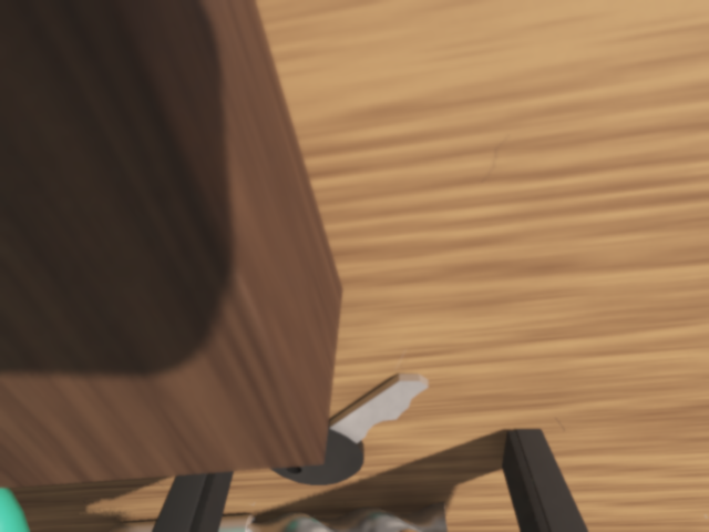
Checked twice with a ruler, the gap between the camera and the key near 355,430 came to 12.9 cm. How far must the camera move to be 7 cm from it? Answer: That would be 5.9 cm.
